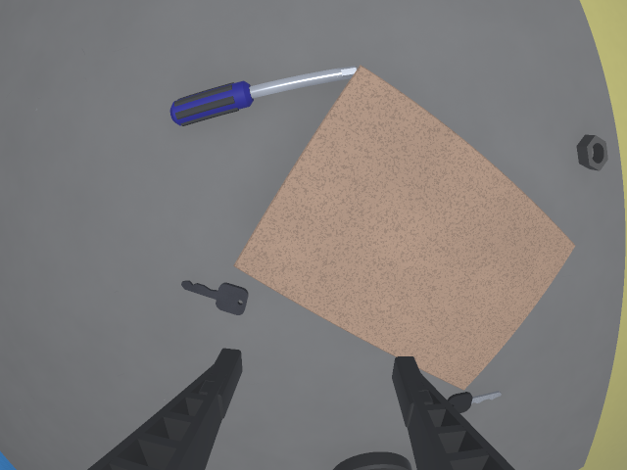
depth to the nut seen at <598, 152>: 202 mm.
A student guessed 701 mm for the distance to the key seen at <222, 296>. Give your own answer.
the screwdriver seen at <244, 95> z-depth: 190 mm.
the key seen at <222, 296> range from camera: 240 mm.
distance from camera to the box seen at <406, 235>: 171 mm.
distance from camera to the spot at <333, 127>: 158 mm.
